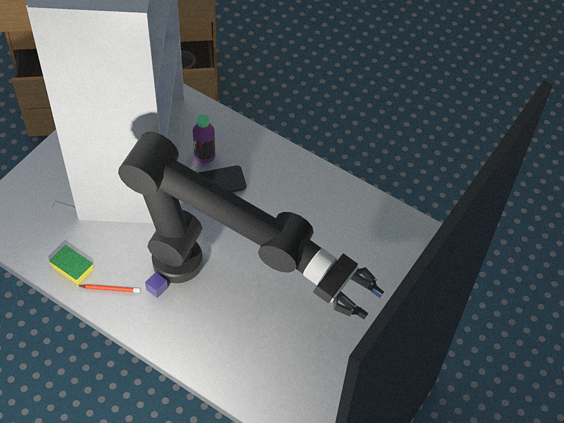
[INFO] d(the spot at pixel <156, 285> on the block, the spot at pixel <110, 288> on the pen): 0.11 m
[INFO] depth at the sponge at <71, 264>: 2.17 m
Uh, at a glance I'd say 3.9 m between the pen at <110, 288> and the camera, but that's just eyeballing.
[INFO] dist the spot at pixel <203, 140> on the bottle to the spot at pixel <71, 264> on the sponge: 0.44 m
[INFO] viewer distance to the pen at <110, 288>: 2.15 m
